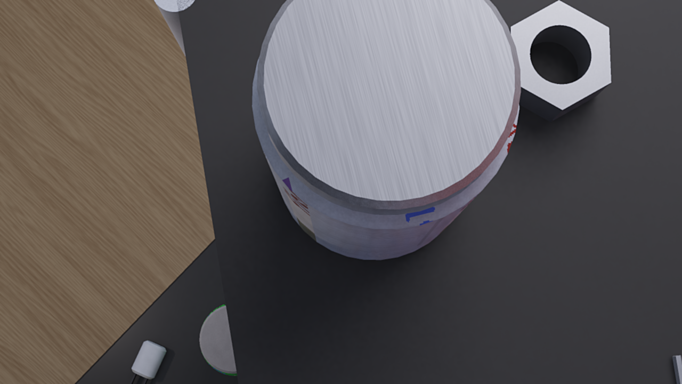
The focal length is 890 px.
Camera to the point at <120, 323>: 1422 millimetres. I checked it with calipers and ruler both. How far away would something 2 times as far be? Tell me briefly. Going by the figure you gave, it's 2844 millimetres.
